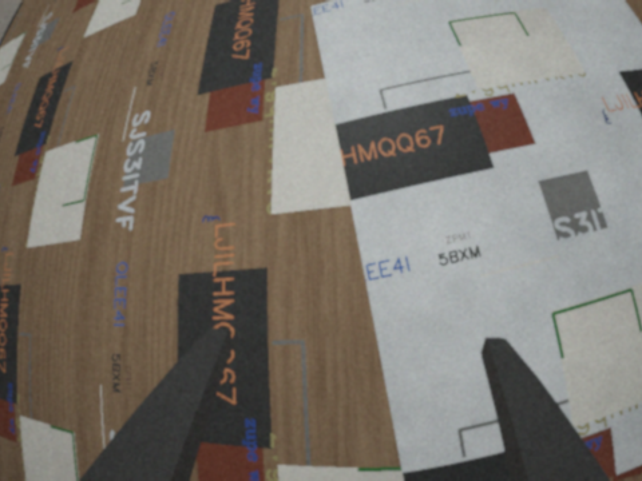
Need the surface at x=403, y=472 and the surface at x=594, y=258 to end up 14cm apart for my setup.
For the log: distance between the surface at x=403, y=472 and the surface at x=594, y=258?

13cm

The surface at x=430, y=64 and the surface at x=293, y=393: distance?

18cm

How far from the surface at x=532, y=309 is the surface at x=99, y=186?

26cm

